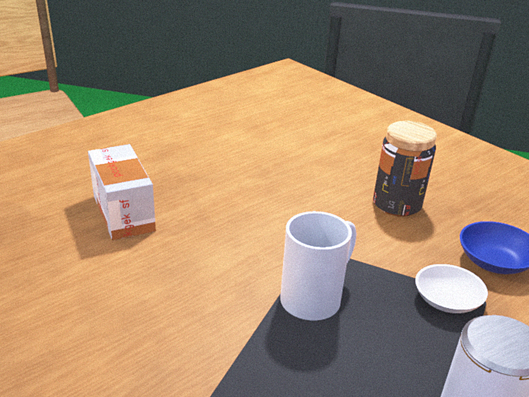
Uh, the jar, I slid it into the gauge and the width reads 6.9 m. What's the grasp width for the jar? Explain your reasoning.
6.9 m can't be right, so I'll go by the picture.
Distance from the camera ≈ 87.2 cm
Edges: (379, 163), (429, 173)
Apparent span = √((429 - 379)² + (173 - 163)²) = 51 px
Focal length ≈ 630 px
Actual span = distance from the camera · apparent span / focal length = 87.2 · 51 / 630 = 7.1 cm
